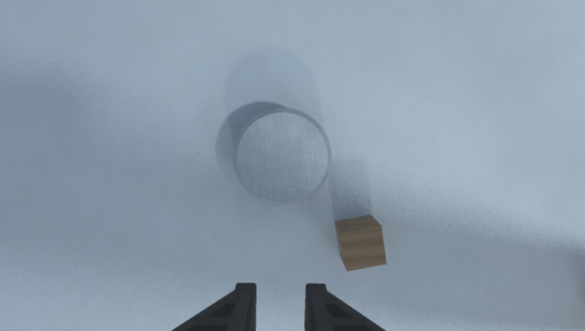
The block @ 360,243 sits 31.9 cm from the camera.
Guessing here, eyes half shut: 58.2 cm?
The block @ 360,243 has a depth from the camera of 31.9 cm.
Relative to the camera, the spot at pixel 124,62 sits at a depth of 32.5 cm.
